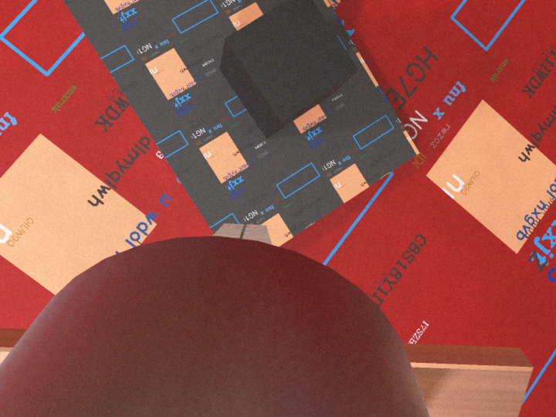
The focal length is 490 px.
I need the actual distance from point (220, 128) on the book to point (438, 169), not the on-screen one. 14.4cm
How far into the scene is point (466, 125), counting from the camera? 32.4cm
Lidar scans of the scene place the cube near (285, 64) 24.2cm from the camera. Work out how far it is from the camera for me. 24.2cm
